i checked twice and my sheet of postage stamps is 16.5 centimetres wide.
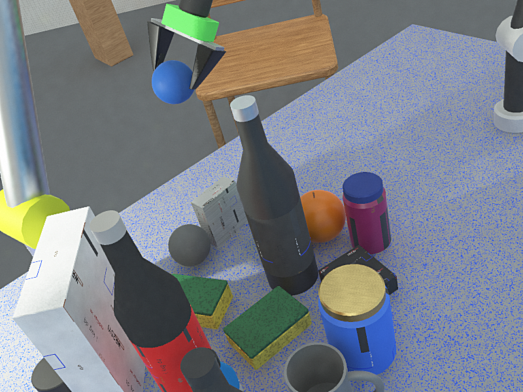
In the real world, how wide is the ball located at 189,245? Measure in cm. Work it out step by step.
Distance from the camera ≈ 87.0 cm
Edge pixels: (174, 260), (204, 229)
Span in pixels = √((204 − 174)² + (260 − 229)²) = 43 px
Focal length ≈ 560 px
Actual span = distance from the camera × span in pixels / focal length = 87.0 × 43 / 560 = 6.7 cm
